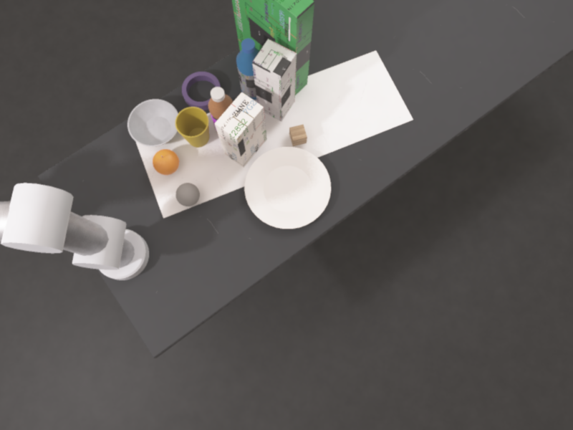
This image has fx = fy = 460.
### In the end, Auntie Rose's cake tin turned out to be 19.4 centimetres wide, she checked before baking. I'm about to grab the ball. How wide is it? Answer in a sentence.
Width-wise, the ball comes in at 5.4 centimetres.

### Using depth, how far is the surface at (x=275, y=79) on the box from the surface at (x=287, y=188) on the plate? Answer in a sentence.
The 3D distance between the surface at (x=275, y=79) on the box and the surface at (x=287, y=188) on the plate comes to 26.6 centimetres.

